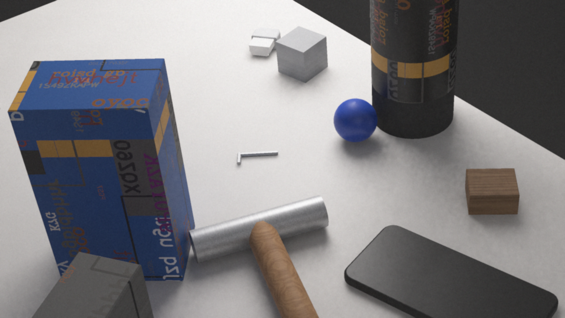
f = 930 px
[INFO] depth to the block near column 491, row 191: 74.8cm
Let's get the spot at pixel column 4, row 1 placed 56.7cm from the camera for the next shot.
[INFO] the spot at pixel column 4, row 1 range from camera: 251.3cm
